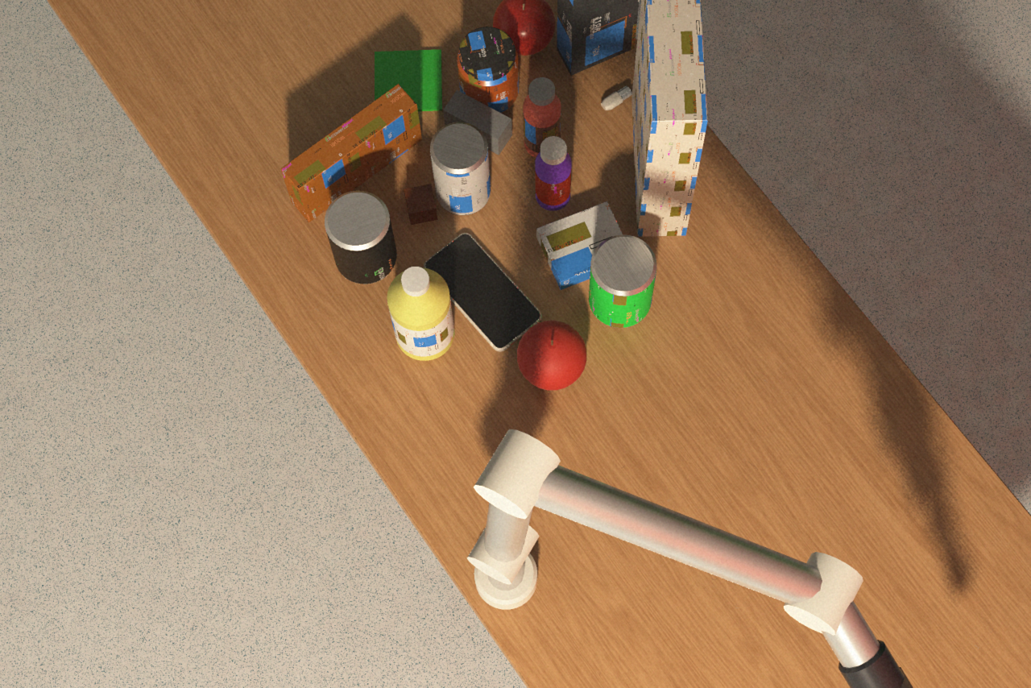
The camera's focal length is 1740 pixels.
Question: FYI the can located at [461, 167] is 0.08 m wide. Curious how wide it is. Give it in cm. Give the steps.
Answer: True span ≈ 8.0 cm (as stated)
No estimate is needed, so the answer is 8.0 cm.
